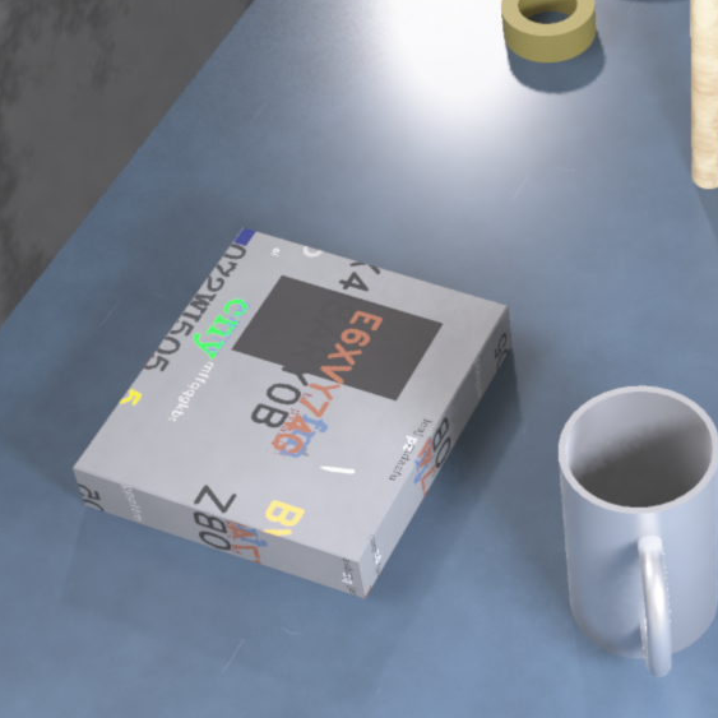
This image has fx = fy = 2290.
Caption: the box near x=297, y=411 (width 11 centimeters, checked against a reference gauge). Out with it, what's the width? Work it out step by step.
True span ≈ 11.0 cm (from the question)
There's nothing to calculate: the width is 11.0 cm.
